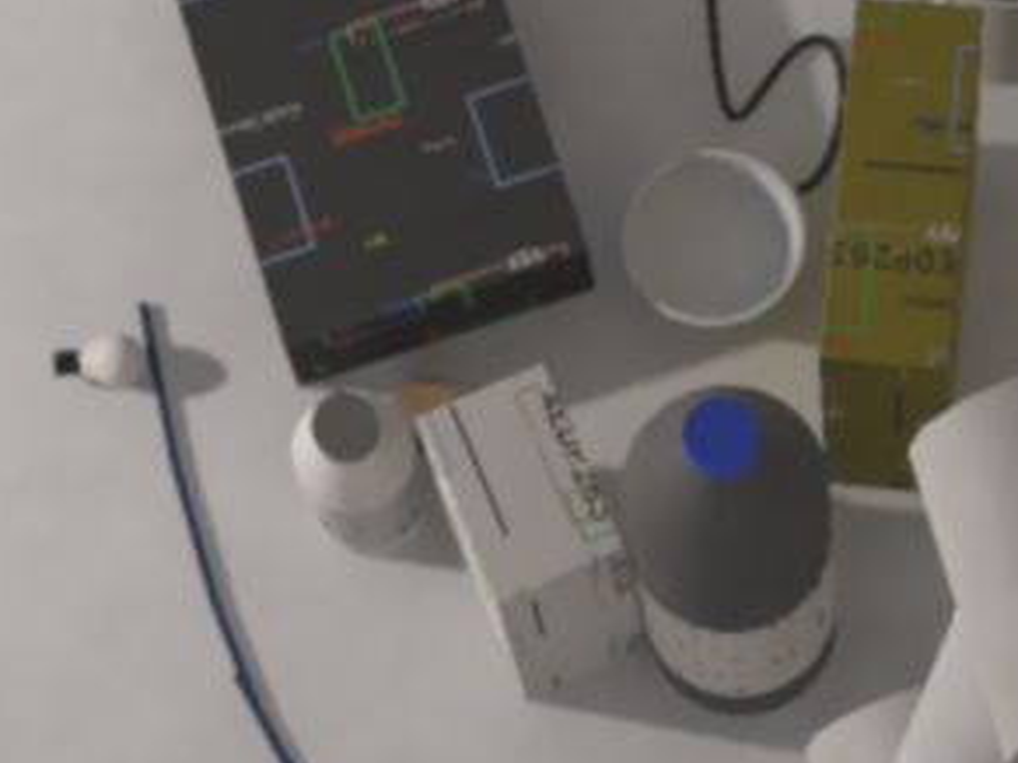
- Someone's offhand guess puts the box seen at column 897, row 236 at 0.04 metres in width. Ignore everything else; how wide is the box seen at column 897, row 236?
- 0.06 metres.
